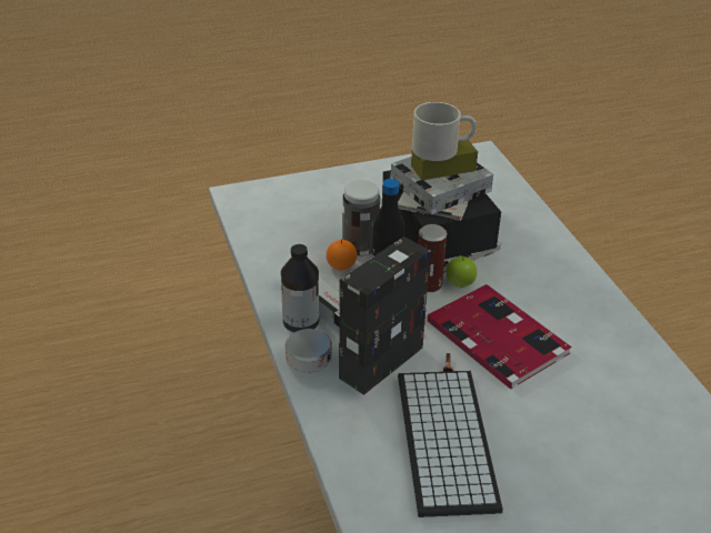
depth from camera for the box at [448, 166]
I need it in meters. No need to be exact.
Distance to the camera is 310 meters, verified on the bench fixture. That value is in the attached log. About 1.9 meters, going by the photo. Is 310 meters a typo?
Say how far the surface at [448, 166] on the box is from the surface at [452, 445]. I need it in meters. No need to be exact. I'd say 0.6 meters.
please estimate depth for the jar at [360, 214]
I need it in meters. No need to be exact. 1.9 meters from the camera.
